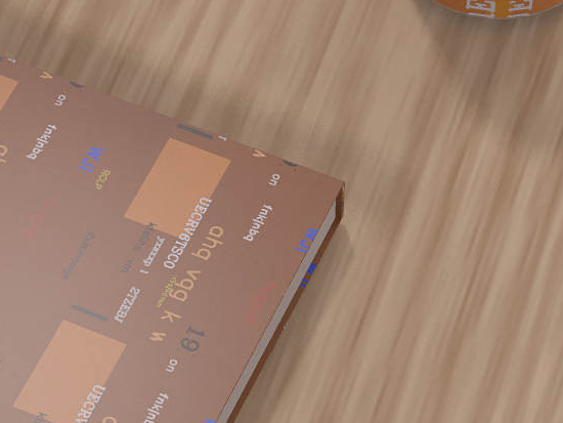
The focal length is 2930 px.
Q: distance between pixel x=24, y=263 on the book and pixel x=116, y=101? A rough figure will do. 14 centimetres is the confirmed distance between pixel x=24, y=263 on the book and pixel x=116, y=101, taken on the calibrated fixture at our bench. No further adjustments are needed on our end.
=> 14 centimetres
